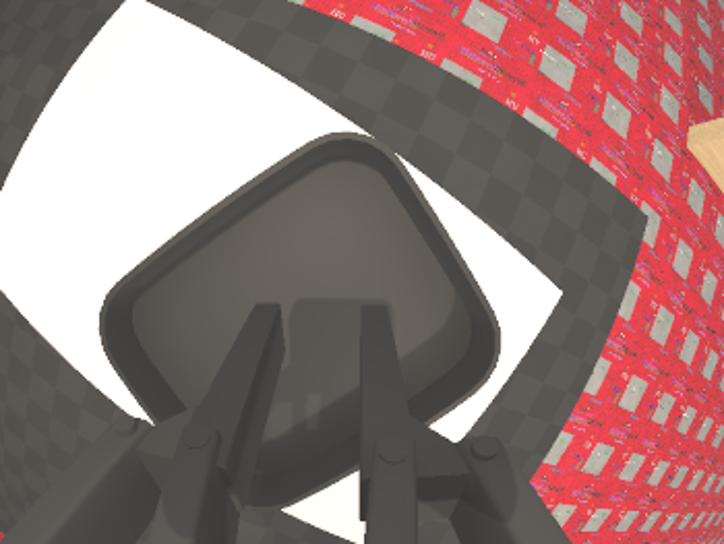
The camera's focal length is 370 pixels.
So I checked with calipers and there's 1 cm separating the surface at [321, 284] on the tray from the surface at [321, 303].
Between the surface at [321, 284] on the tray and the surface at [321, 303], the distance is 1 cm.
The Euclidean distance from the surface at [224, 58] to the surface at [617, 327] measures 96.7 cm.
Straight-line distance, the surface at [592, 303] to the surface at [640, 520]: 142.7 cm.
